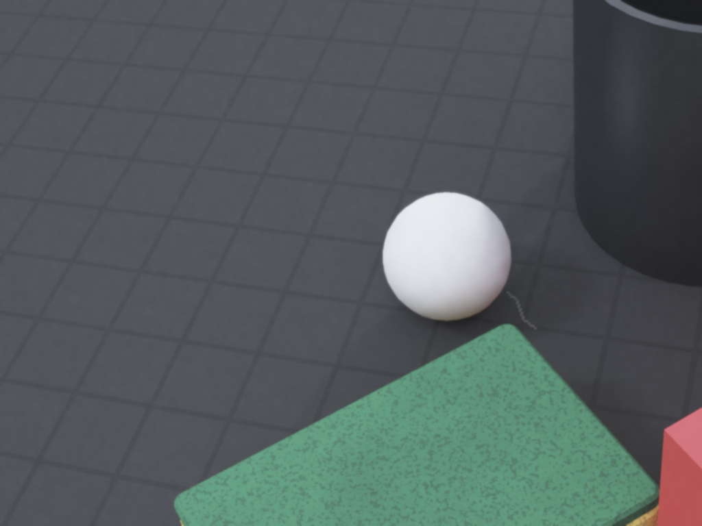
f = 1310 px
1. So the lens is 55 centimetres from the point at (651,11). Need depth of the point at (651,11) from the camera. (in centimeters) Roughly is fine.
The depth is 55 centimetres.
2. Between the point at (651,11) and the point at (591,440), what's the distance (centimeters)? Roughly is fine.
Straight line: 21 centimetres.
